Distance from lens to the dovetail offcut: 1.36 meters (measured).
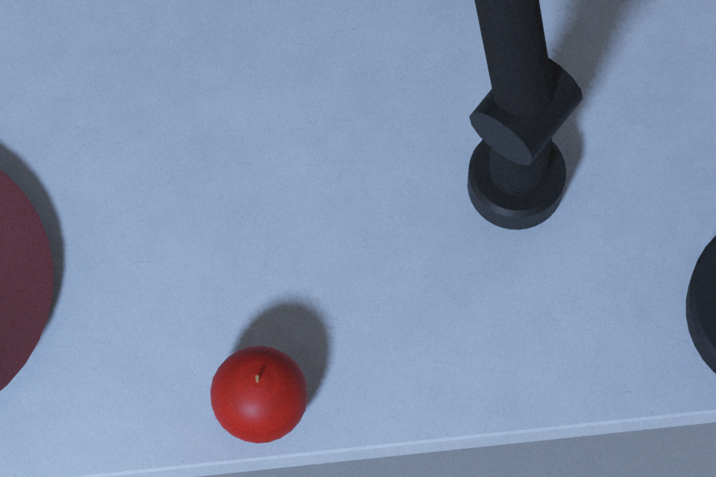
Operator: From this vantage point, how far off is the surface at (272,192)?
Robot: ~2.29 meters.
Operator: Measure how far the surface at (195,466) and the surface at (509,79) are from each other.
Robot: ~0.4 meters.
